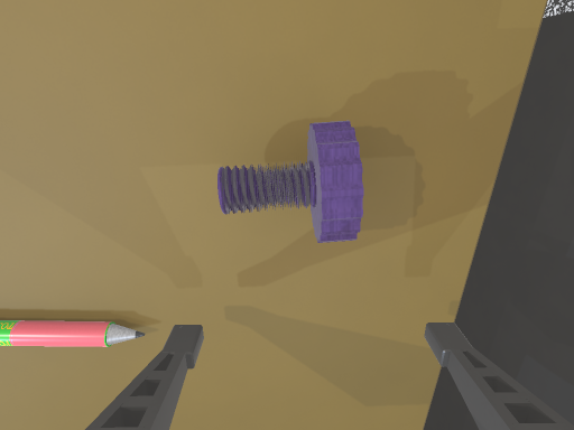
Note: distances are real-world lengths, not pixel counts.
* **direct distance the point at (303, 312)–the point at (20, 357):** 13 cm
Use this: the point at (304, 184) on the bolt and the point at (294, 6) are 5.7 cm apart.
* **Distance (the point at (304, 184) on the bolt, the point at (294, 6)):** 5.7 cm
